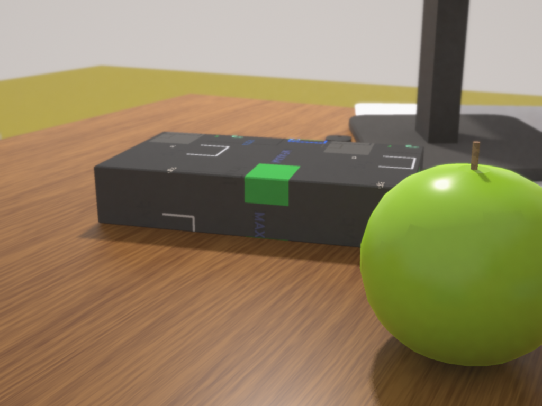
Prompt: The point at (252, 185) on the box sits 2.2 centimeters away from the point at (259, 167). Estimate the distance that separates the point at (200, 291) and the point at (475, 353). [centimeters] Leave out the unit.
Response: 13.4

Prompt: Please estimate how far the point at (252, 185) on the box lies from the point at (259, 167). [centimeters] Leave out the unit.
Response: 2.2

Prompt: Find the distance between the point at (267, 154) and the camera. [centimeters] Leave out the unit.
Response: 42.5

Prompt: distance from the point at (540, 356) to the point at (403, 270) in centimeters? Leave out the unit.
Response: 7.6

